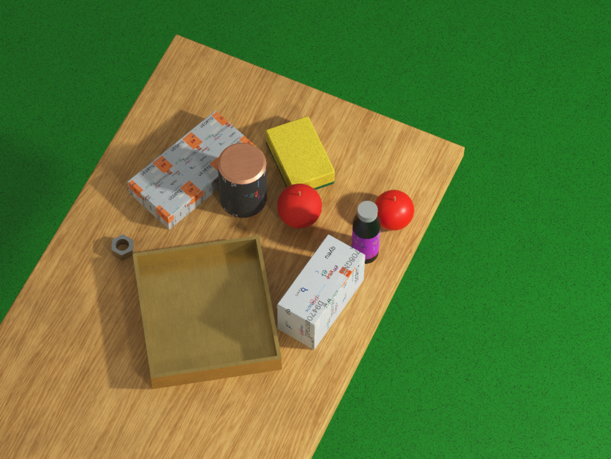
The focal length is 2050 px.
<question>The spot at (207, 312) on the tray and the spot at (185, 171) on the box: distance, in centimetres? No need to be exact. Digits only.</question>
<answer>23</answer>
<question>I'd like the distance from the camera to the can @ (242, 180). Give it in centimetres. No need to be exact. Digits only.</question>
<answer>310</answer>
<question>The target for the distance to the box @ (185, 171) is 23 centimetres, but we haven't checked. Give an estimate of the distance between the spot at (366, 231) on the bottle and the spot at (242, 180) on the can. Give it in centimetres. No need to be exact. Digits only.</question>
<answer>20</answer>
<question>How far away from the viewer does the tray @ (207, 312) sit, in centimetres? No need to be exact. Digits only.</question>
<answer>310</answer>
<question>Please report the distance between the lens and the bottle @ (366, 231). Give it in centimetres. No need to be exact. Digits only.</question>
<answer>307</answer>
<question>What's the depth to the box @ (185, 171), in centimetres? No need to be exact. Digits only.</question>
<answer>319</answer>
